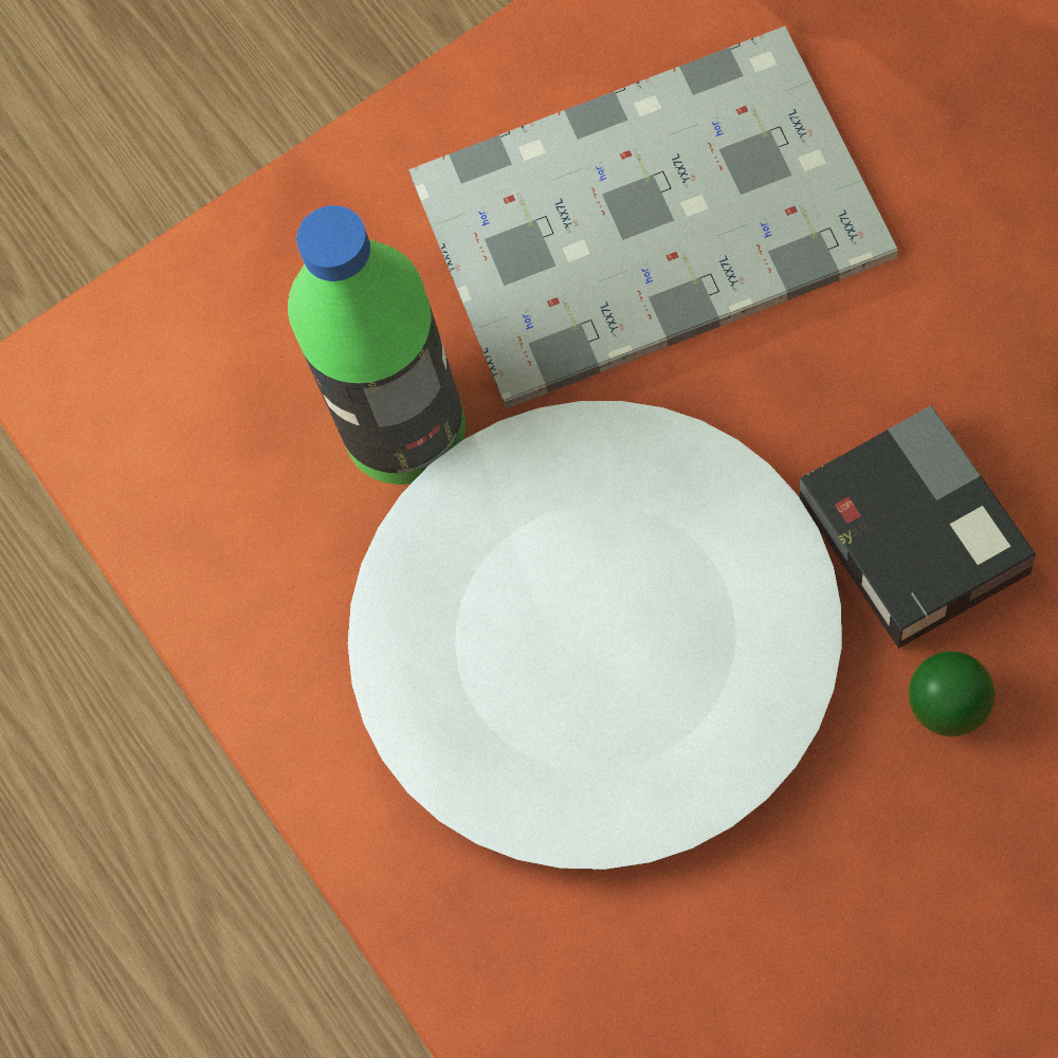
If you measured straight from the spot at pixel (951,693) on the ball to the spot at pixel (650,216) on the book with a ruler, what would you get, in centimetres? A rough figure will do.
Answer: 31
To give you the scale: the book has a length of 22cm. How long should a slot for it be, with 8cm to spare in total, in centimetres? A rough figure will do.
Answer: 30
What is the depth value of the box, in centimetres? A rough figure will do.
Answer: 111
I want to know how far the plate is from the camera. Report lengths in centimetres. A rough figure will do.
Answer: 113
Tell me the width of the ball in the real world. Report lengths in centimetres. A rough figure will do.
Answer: 4
